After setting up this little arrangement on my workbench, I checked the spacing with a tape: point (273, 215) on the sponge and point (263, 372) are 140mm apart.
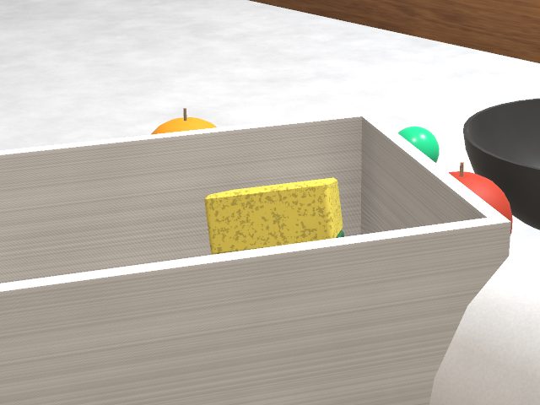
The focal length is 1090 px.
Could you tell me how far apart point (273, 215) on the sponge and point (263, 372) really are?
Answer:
140mm
